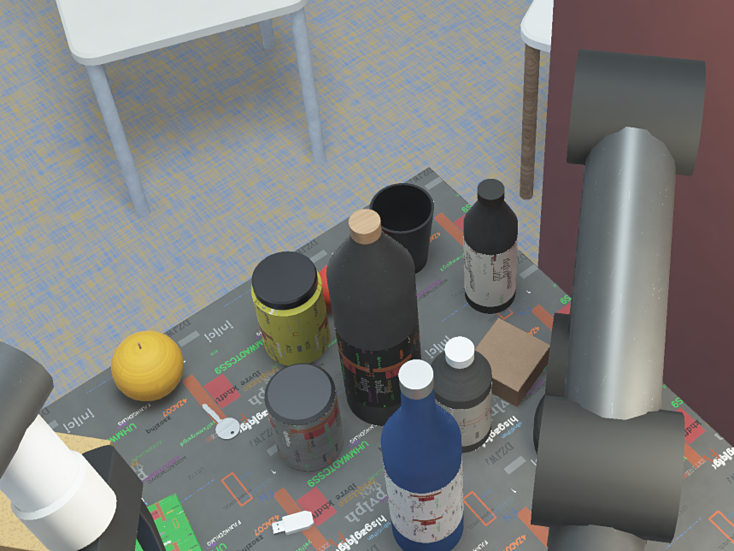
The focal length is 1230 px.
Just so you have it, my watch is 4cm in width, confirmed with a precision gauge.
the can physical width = 7cm
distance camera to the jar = 134cm
